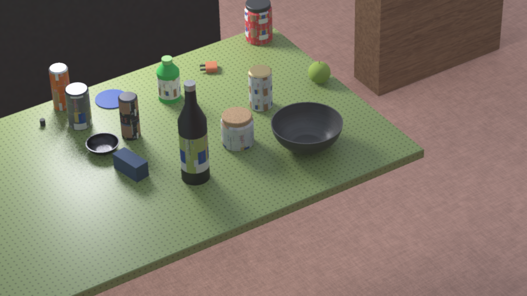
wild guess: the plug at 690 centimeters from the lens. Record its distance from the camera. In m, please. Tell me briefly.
The depth of the plug is 4.28 m.
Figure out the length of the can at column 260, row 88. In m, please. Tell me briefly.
The span of the can at column 260, row 88 along its longest direction is 0.13 m.
